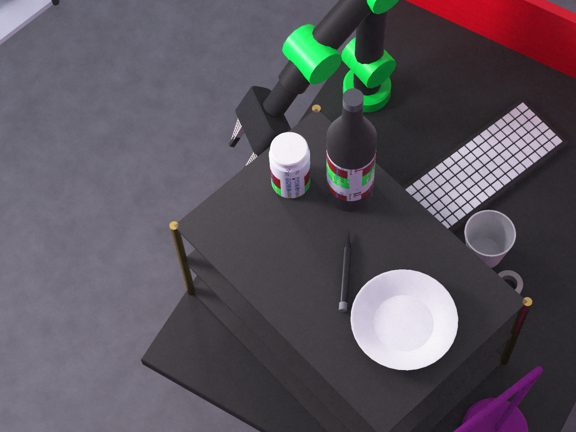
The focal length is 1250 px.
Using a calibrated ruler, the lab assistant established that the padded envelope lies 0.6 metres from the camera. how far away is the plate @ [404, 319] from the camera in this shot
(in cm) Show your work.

Physical span ≈ 16.6 cm
Opposite edges: (350, 319), (457, 319)
Span in pixels = 457 - 350 = 107 px
Depth = focal length · physical span / span in pixels = 1250 · 16.6 / 107 = 193.9 cm
